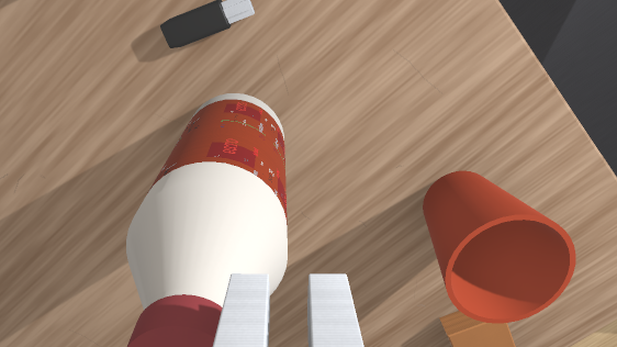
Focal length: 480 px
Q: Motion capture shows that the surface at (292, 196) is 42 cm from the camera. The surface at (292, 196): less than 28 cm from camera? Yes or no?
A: no
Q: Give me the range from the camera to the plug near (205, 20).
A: about 34.2 cm
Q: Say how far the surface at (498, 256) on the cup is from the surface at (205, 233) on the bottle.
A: about 28.3 cm
